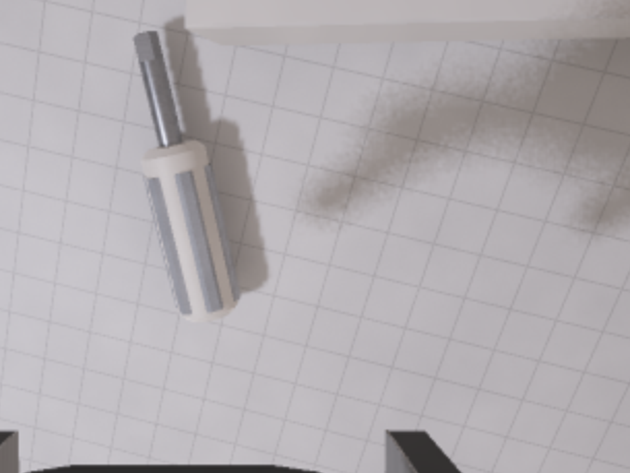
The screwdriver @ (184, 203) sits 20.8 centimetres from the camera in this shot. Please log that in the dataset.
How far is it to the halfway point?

10.4 centimetres

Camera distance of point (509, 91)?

22.9 centimetres

